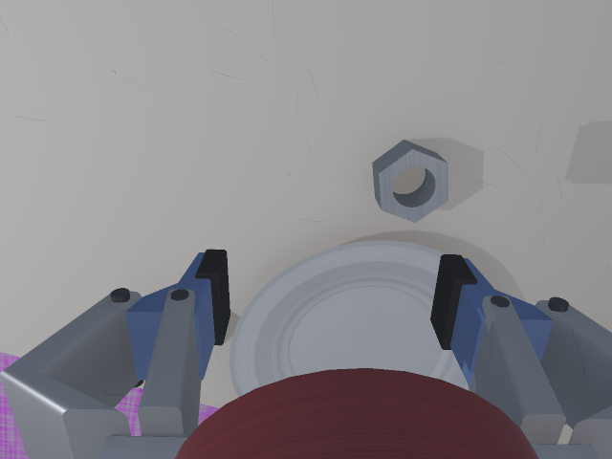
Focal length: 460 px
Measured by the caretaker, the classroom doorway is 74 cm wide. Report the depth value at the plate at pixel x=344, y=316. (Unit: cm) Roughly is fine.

32

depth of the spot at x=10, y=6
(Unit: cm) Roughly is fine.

23

